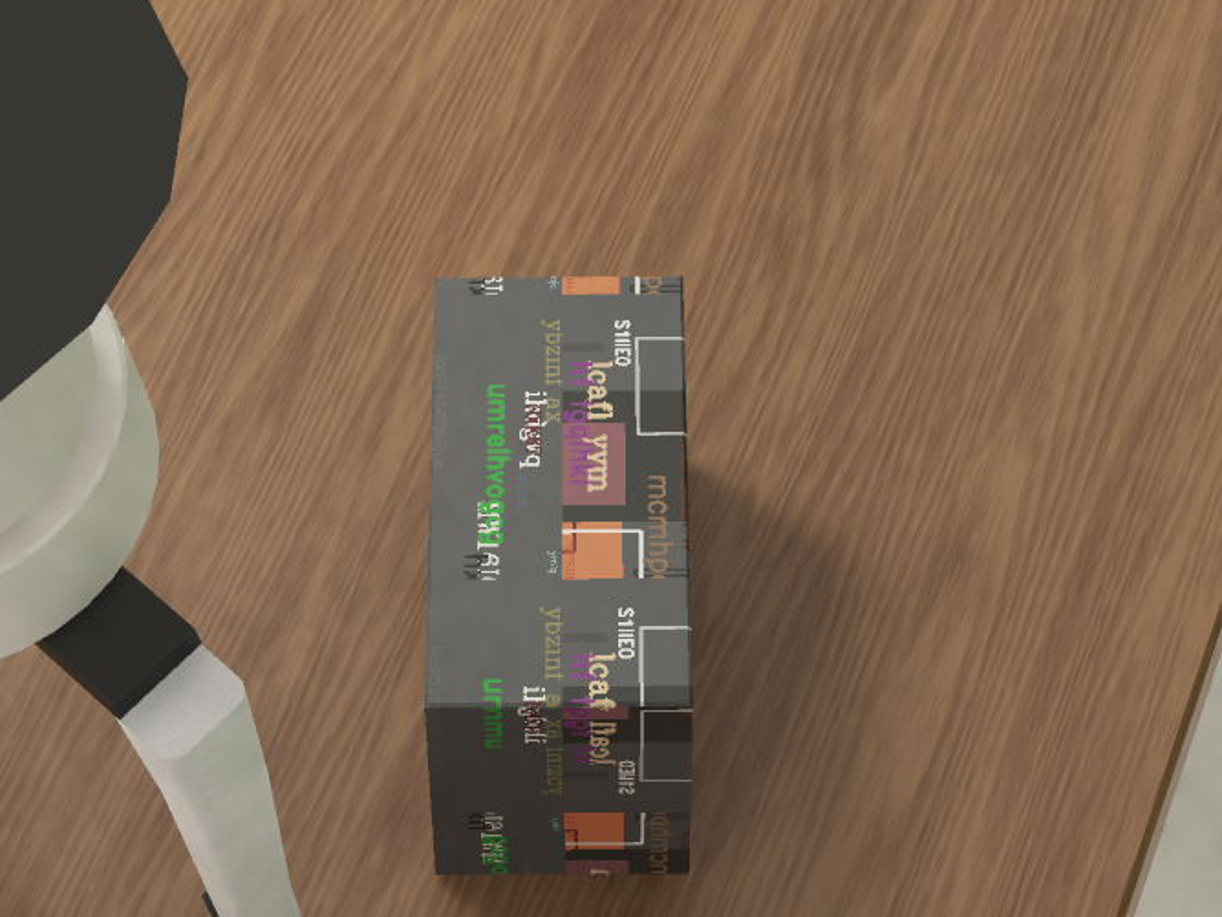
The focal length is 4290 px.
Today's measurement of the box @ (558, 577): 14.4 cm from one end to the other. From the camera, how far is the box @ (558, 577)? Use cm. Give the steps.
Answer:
Real size = 14.4 cm (your figure)
Edges: (558, 277), (558, 873)
Size in pixels = 873 - 277 = 596 px
Distance = focal length * real size / size in pixels = 4290 * 14.4 / 596 = 103.7 cm
